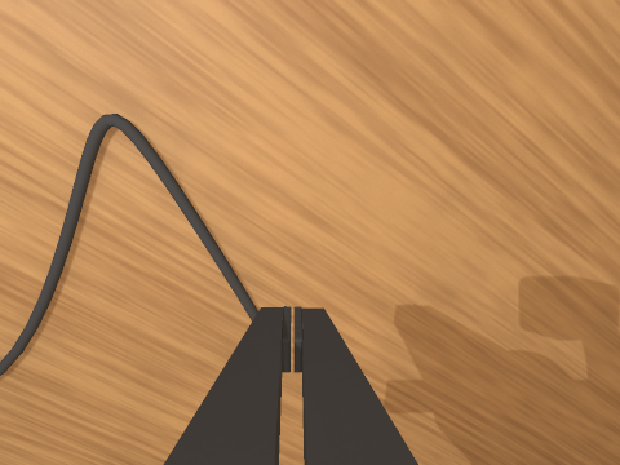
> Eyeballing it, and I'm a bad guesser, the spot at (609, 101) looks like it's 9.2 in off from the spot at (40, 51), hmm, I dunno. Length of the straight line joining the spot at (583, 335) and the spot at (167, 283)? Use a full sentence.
Between the spot at (583, 335) and the spot at (167, 283), the distance is 10.3 in.
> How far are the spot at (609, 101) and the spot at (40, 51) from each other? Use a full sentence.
A string stretched from the spot at (609, 101) to the spot at (40, 51) would measure 10.8 in.
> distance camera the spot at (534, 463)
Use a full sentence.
The camera sees the spot at (534, 463) at a depth of 11.5 in.
